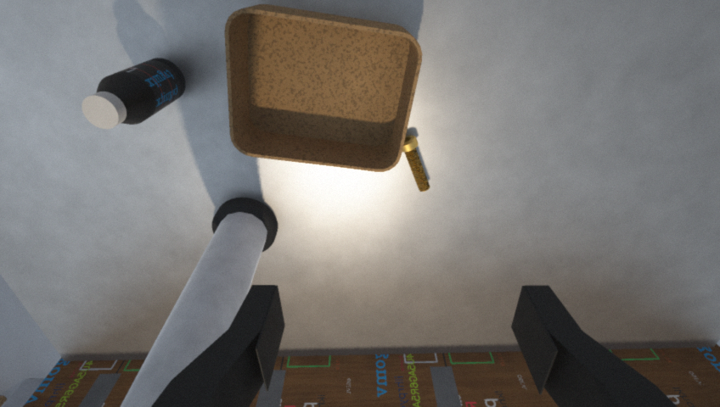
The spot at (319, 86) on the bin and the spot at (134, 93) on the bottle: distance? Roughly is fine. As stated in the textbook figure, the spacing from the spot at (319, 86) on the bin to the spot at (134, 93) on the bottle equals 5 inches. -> I get 5 inches.
